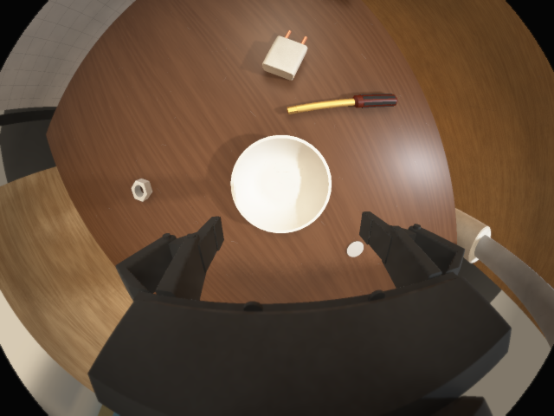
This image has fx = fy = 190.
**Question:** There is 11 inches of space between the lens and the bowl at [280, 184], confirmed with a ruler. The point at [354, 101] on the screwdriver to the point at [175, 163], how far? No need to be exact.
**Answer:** around 11 inches

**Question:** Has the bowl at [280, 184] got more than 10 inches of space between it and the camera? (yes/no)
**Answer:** yes

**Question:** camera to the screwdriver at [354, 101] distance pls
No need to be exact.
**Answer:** around 9 inches

